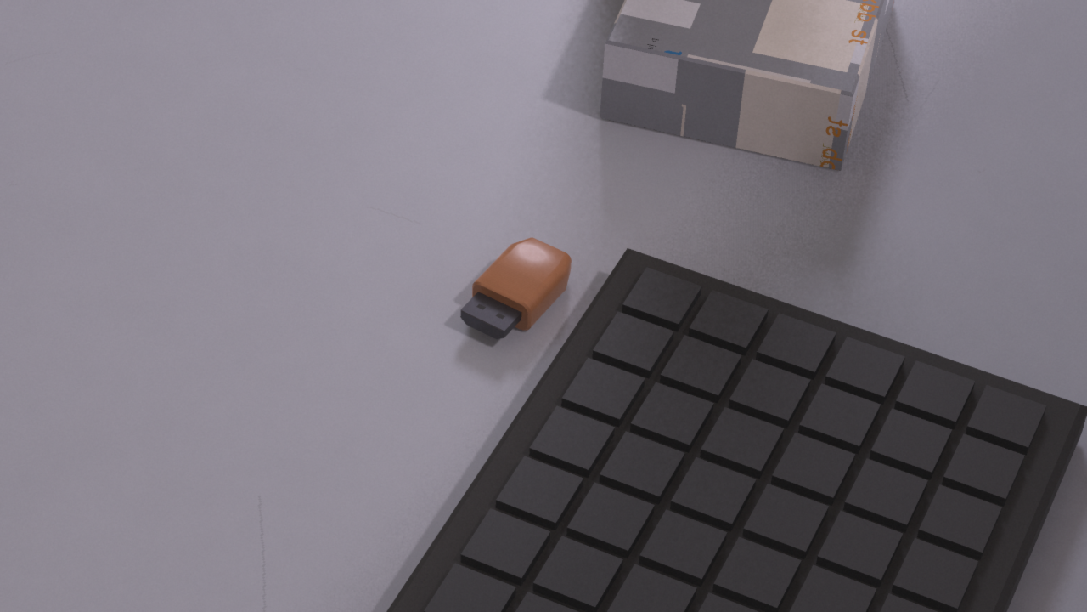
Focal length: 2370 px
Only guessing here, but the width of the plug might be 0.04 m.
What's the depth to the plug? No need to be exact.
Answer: About 0.64 m.
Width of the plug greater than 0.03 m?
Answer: no
